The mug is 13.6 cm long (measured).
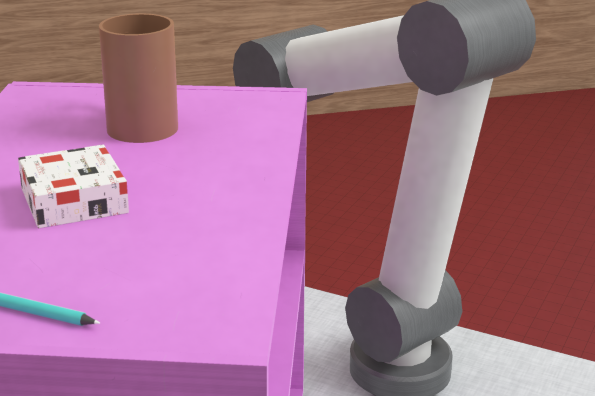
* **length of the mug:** 13.6 cm
